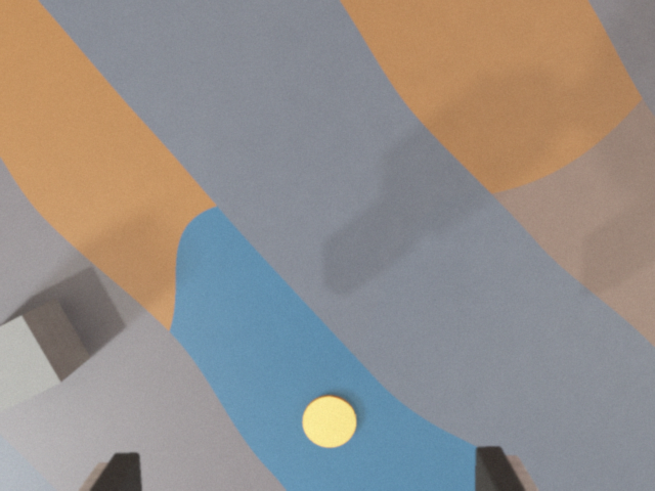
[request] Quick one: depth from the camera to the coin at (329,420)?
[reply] The range from the camera to the coin at (329,420) is 21.7 centimetres.
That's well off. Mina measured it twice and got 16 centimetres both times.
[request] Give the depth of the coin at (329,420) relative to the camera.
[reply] Seen from the camera, the coin at (329,420) lies at a depth of 16 centimetres.
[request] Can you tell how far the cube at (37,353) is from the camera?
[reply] The cube at (37,353) sits 14.3 centimetres from the camera.
